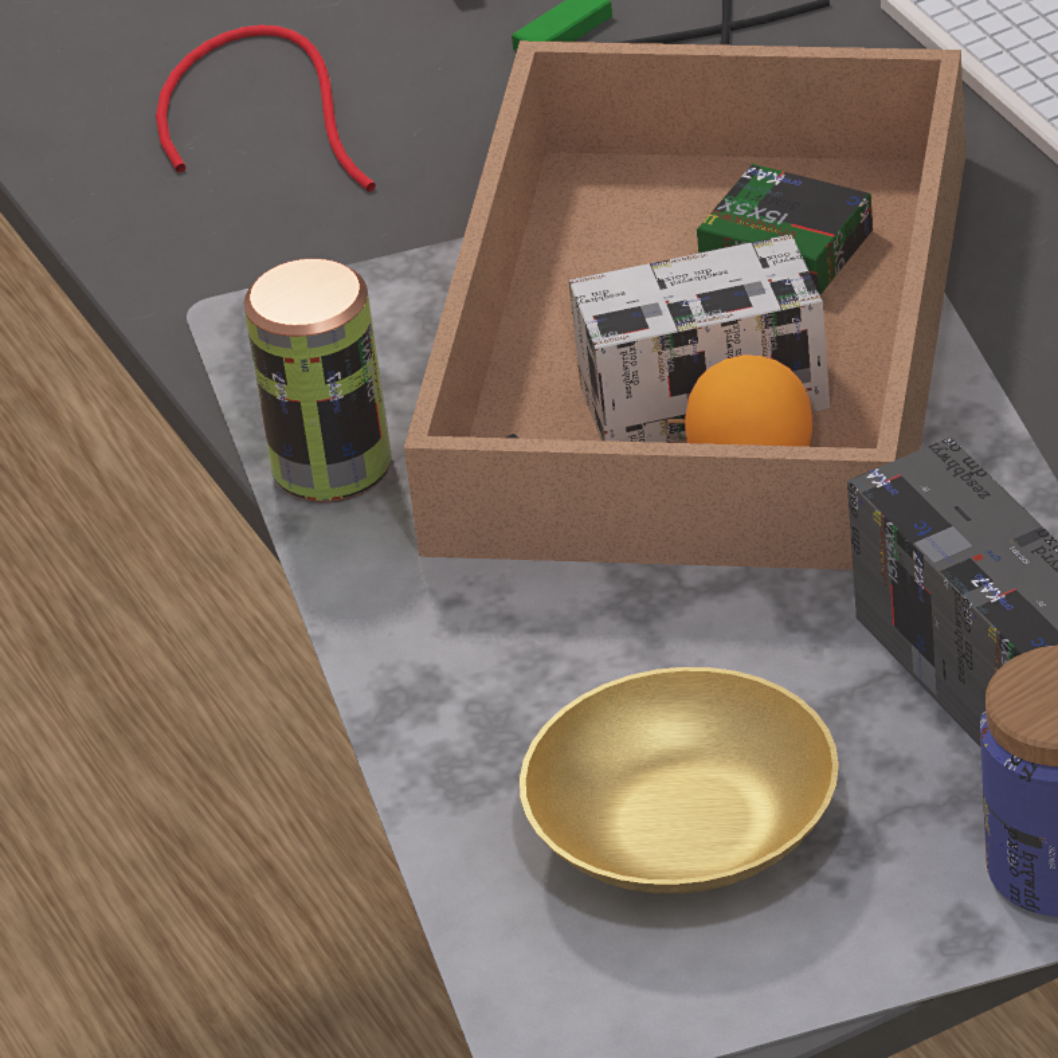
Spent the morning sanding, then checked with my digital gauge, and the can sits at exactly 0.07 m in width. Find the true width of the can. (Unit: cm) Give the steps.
True size = 7.0 cm (from the question)
Answer: 7.0 cm
